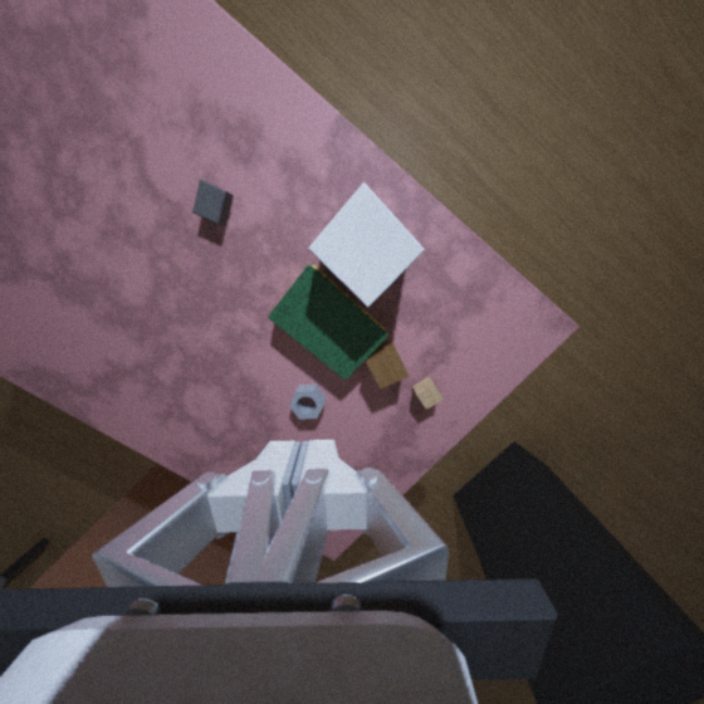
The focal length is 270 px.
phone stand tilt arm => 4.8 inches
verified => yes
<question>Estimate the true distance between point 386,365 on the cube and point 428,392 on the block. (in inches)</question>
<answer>~2.6 inches</answer>
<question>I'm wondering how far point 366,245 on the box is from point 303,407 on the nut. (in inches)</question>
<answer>~8.6 inches</answer>
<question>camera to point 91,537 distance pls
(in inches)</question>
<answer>~41.1 inches</answer>
